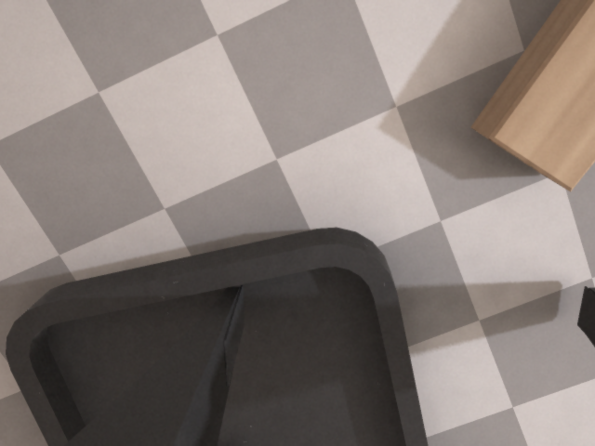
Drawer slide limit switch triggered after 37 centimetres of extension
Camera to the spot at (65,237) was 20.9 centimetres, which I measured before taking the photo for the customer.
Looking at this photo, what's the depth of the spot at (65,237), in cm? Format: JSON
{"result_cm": 20.9}
